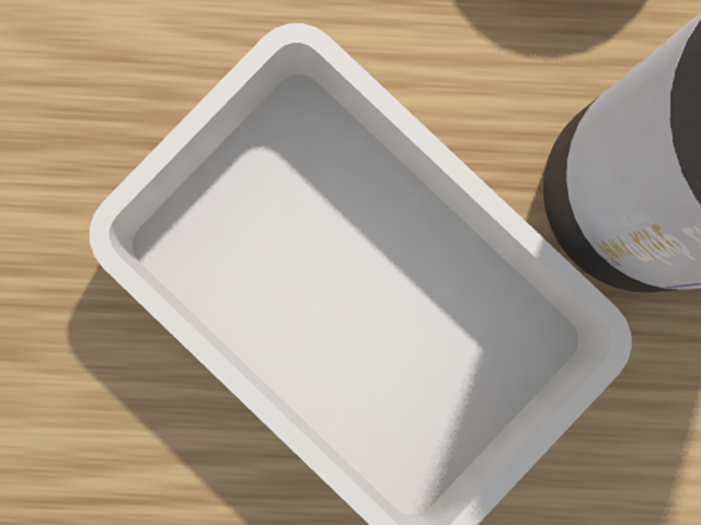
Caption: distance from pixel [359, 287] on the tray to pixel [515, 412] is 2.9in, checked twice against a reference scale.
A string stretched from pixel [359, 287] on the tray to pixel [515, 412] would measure 2.9in.
